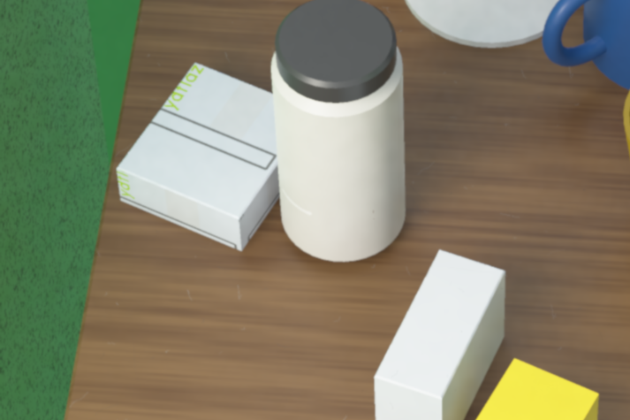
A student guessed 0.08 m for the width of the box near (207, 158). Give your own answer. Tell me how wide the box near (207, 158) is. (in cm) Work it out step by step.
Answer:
Distance from the camera ~ 162.2 cm
Opposite edges: (147, 126), (279, 181)
Apparent span = sqrt((279 - 147)**2 + (181 - 126)**2) = 143 px
Focal length ~ 3220 px
Real span = distance from the camera * apparent span / focal length = 162.2 * 143 / 3220 = 7.2 cm
